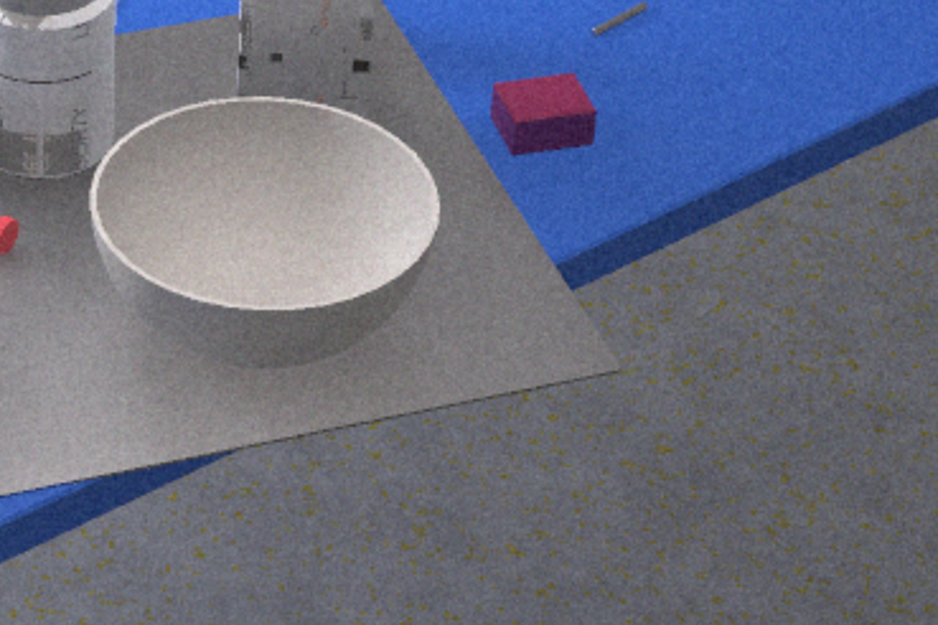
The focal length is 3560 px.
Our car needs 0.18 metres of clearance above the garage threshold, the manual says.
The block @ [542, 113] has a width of 0.05 metres.
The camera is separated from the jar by 1.84 metres.
